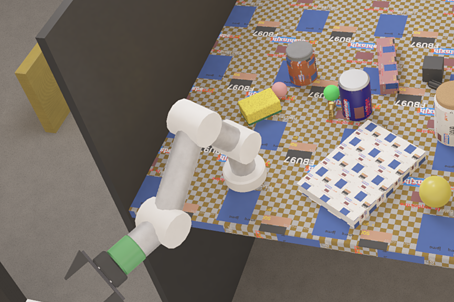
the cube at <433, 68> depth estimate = 1.85 m.
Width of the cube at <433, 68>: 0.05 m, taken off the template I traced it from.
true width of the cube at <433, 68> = 0.05 m.
